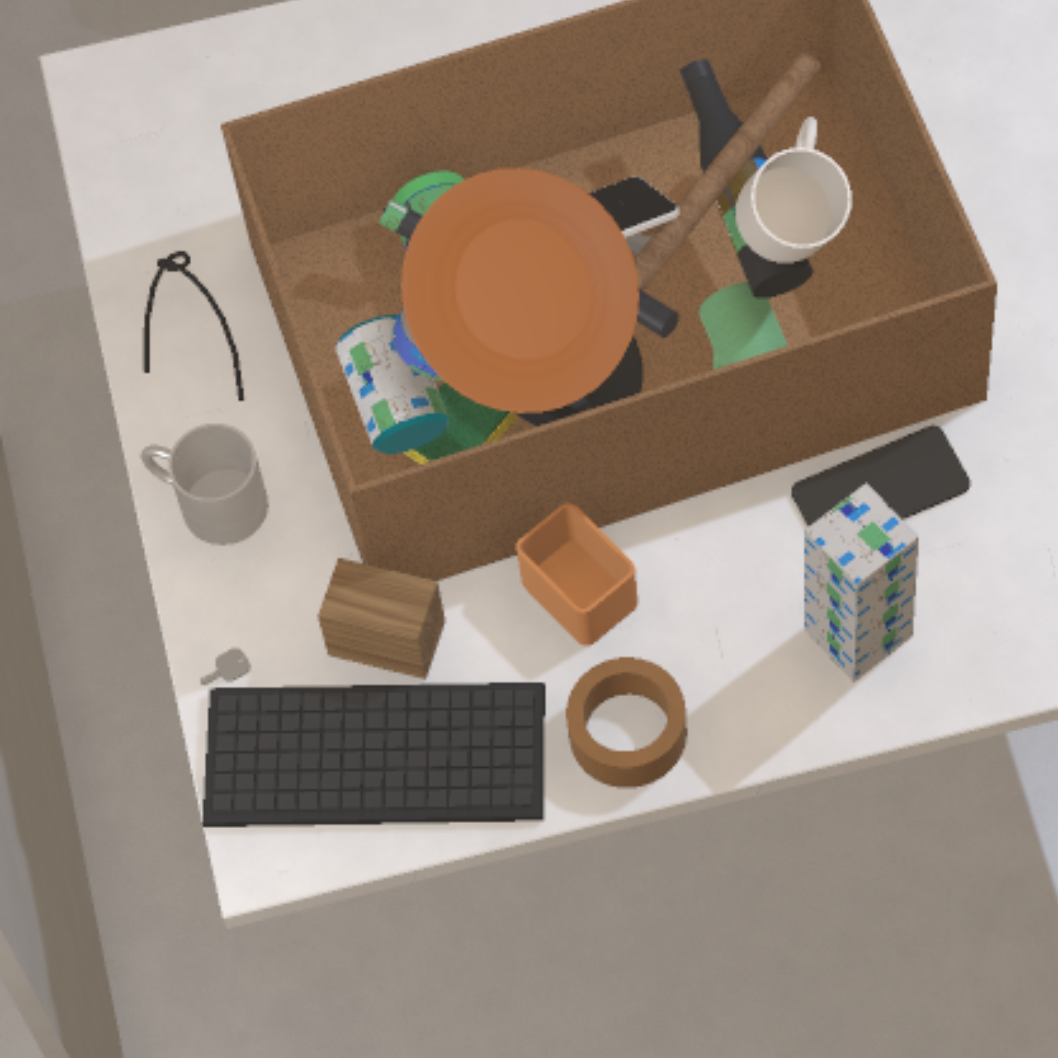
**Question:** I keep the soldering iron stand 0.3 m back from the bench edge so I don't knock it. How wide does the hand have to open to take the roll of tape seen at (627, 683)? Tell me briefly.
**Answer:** About 0.1 m.

